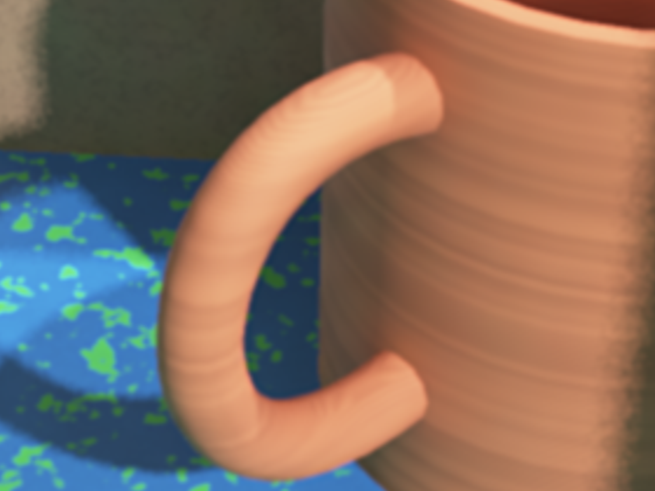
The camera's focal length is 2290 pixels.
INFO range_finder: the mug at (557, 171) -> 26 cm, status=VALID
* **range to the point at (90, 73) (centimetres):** 35.9
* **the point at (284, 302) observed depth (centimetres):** 34
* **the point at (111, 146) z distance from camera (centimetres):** 36.7
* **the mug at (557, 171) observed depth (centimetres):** 26
